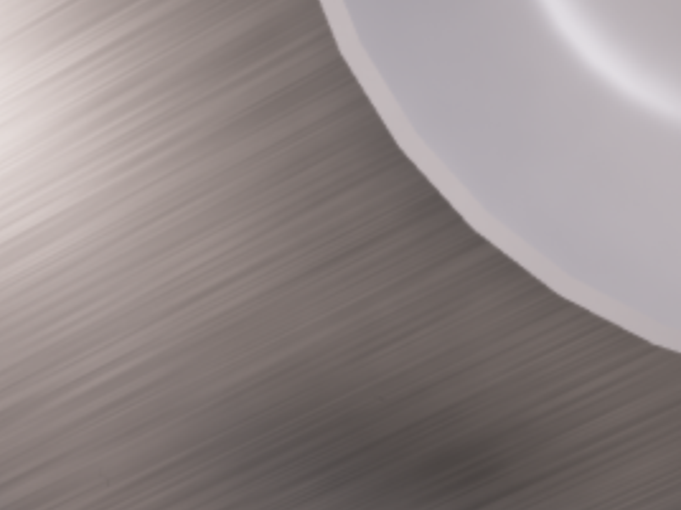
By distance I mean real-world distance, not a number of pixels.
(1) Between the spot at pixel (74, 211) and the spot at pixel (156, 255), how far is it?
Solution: 1.8 centimetres
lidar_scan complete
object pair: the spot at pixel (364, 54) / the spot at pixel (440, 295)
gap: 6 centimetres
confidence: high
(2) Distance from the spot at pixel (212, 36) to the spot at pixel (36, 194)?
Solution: 4.6 centimetres
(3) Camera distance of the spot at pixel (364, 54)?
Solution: 11.9 centimetres
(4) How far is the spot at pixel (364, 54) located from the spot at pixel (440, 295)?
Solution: 6 centimetres
